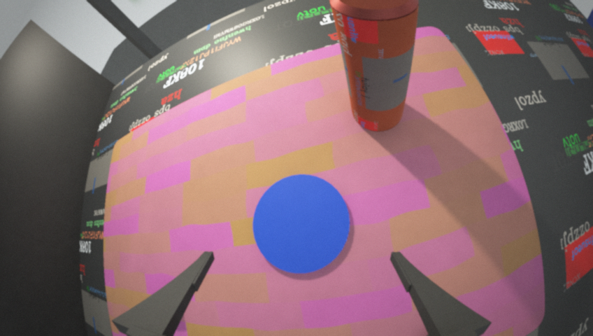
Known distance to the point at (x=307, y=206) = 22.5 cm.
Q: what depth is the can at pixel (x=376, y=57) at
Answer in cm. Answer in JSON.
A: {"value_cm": 13.1}
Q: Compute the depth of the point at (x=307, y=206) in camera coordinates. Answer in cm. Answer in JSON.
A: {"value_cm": 22.5}
